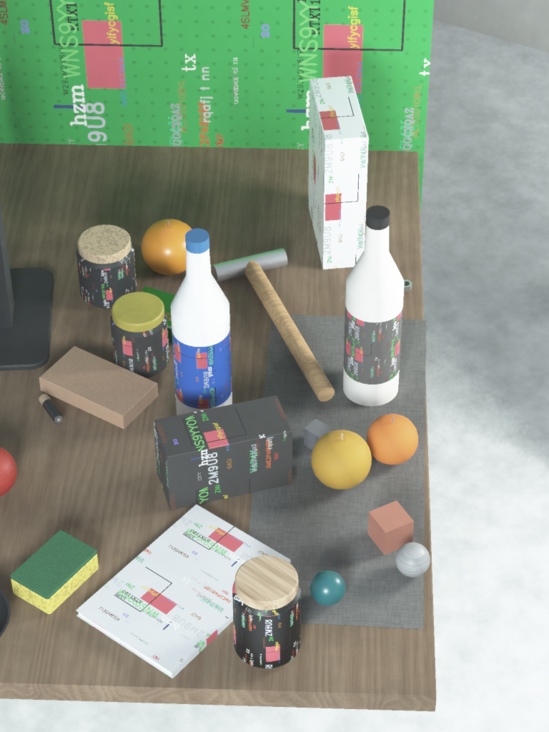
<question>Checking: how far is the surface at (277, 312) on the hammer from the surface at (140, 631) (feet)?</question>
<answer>2</answer>
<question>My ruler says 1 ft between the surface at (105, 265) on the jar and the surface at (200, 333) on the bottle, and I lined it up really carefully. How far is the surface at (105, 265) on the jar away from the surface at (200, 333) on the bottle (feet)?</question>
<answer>1</answer>
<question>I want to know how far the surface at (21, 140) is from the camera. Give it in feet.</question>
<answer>9.5</answer>
